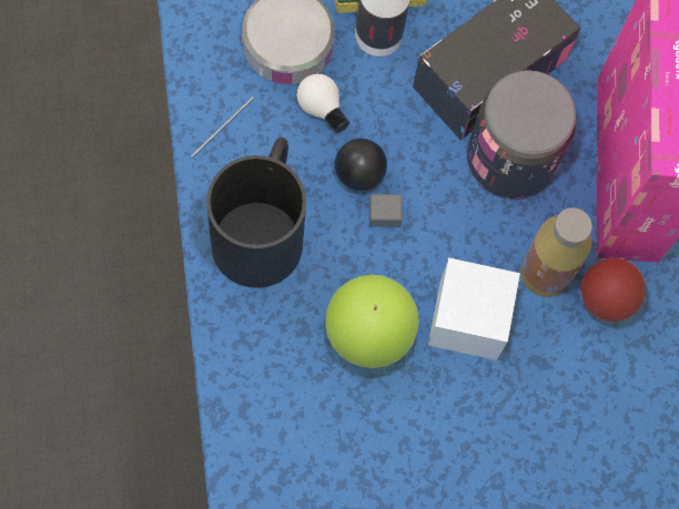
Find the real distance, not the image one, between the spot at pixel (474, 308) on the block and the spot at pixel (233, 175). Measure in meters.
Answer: 0.23 metres.
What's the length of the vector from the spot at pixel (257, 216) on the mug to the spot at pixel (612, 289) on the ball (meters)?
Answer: 0.32 metres.
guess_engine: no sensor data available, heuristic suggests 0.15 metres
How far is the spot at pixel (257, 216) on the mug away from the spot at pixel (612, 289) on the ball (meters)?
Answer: 0.32 metres.
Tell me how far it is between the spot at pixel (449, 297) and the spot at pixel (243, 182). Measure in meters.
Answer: 0.2 metres.
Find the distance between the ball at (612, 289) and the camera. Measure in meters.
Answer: 1.28 metres.
